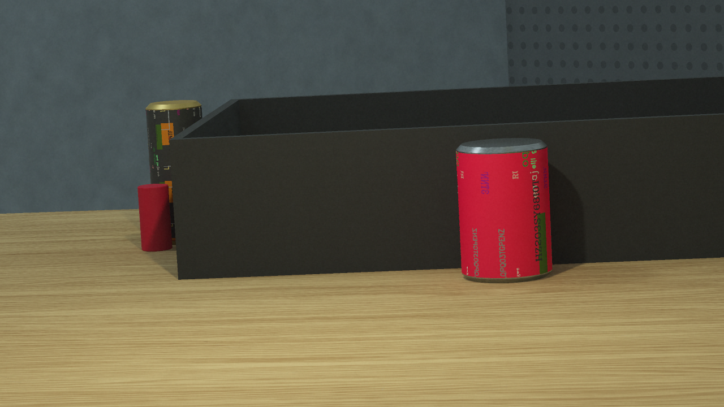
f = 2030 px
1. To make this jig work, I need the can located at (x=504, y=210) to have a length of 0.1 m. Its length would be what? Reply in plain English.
The longest visible dimension of the can located at (x=504, y=210) is 0.12 m.
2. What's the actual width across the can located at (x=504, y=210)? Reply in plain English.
The can located at (x=504, y=210) has a width of 0.07 m.
